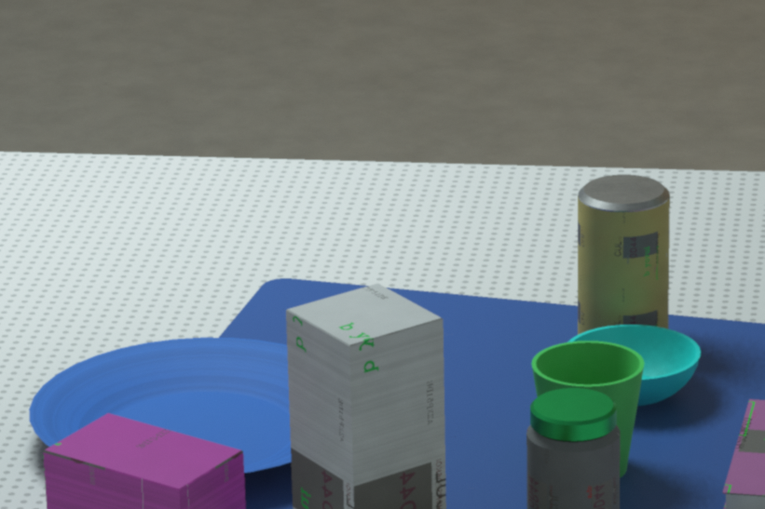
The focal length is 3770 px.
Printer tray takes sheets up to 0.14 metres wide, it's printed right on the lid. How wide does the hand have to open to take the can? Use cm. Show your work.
Distance from the camera ≈ 272.8 cm
Opposite edges: (578, 254), (668, 254)
Span in pixels = 668 - 578 = 90 px
Physical span = distance from the camera × span in pixels / focal length = 272.8 × 90 / 3770 = 6.5 cm
